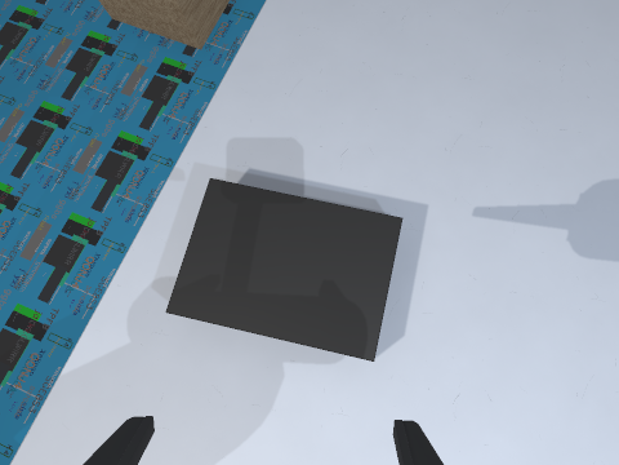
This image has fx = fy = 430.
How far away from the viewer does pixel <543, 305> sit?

Approximately 35.1 cm

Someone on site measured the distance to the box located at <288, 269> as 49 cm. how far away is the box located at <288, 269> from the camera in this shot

49 cm

